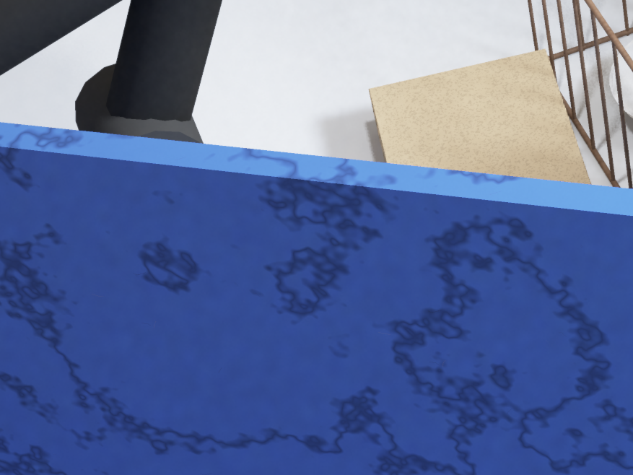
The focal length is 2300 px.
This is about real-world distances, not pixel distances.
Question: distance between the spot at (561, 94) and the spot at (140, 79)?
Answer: 0.43 meters.

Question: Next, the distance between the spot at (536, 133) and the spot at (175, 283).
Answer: 0.71 meters.

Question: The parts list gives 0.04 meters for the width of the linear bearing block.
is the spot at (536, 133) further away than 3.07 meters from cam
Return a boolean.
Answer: False

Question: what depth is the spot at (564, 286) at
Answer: 1.25 meters.

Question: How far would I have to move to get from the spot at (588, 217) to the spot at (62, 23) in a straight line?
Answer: 0.74 meters.

